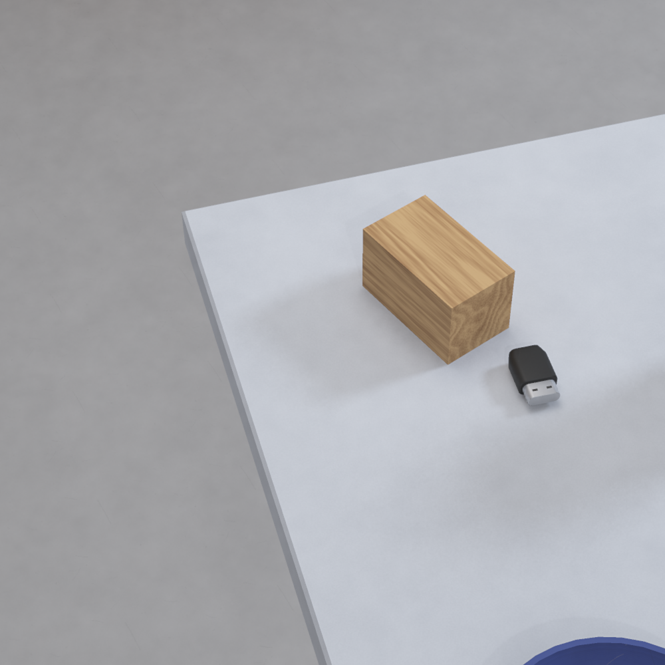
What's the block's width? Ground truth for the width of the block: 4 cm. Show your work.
Physical size ≈ 4.0 cm (given)
There's nothing to calculate: the width is 4.0 cm.
